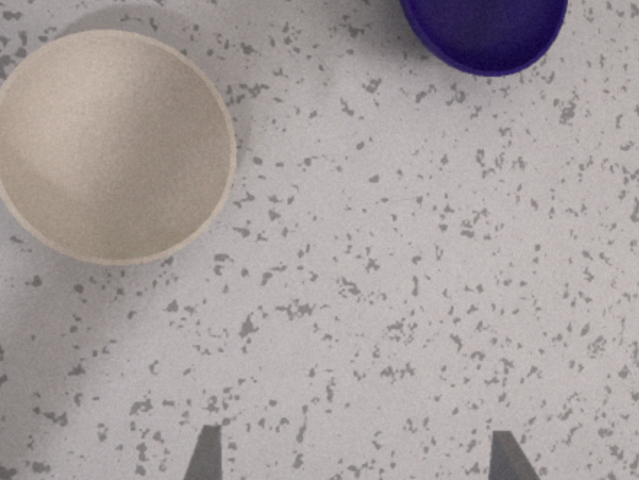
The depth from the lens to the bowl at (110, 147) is 10.9 inches.
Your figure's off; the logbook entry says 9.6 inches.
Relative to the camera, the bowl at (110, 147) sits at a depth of 9.6 inches.
